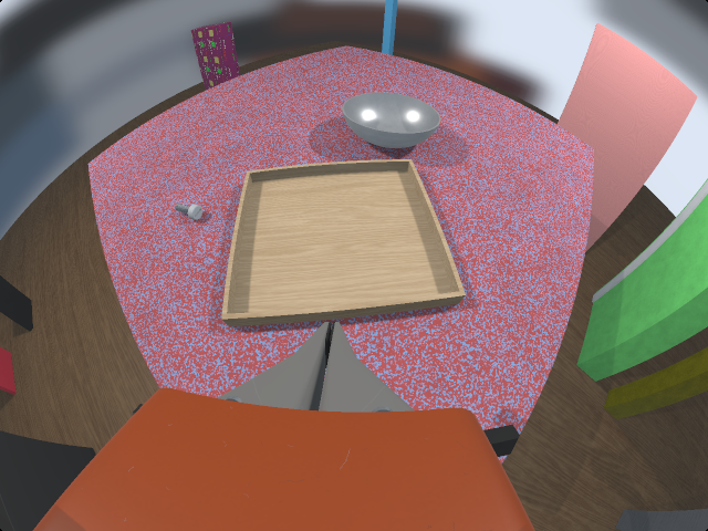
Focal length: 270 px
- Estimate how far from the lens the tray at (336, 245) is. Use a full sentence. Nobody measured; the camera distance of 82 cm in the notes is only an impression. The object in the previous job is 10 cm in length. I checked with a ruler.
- Relative to the camera, the tray at (336, 245) sits at a depth of 34 cm.
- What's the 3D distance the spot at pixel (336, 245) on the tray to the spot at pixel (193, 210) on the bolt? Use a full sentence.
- The 3D distance between the spot at pixel (336, 245) on the tray and the spot at pixel (193, 210) on the bolt comes to 22 cm.
